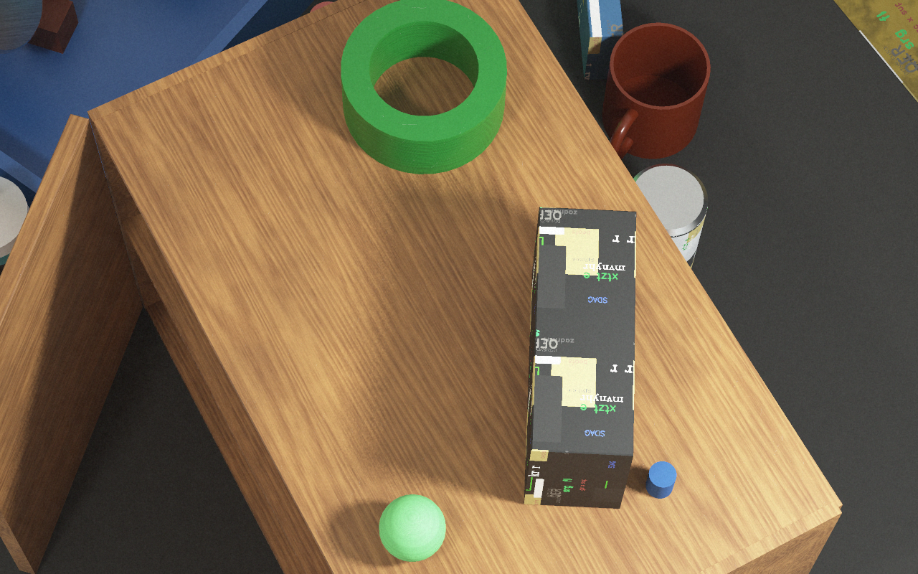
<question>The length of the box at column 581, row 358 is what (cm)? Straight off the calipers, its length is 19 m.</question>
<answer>I think there's been a mix-up: it looks like 19 centimetres, not 19 m.</answer>
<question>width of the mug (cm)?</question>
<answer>8 centimetres.</answer>
